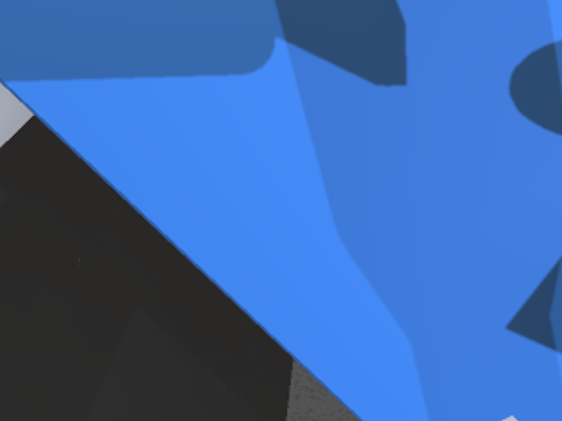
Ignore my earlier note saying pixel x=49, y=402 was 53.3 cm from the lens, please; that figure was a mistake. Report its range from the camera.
61.3 cm.
